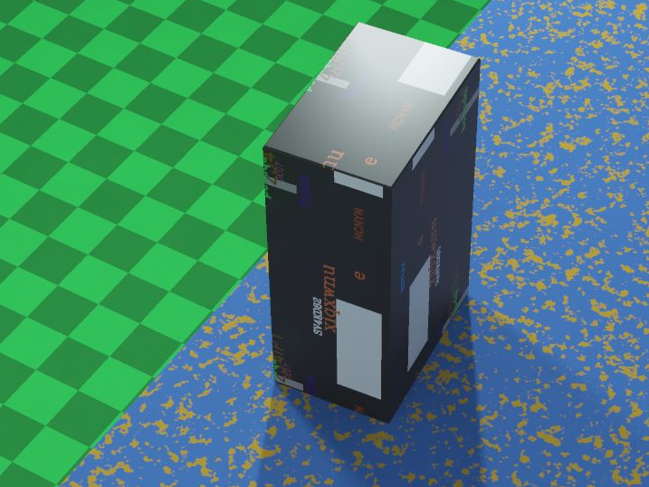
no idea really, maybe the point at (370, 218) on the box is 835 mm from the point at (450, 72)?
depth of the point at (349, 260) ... 897 mm
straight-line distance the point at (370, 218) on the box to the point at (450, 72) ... 84 mm
